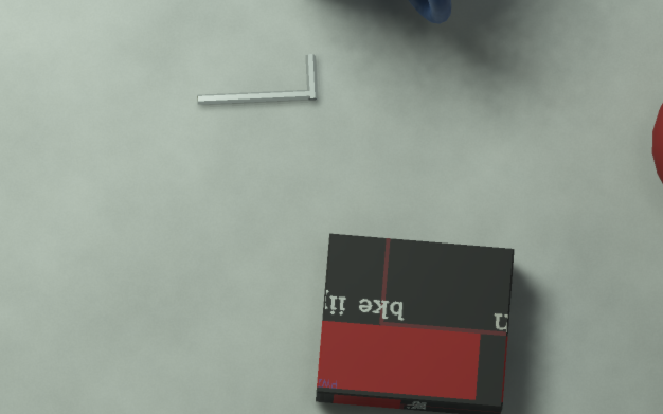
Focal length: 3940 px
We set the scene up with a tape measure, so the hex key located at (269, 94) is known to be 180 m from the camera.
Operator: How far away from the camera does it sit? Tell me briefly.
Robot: It looks closer to 184 centimetres, so I'd double-check that 180 m.
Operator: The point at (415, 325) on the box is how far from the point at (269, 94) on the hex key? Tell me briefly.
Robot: I get 13 centimetres.
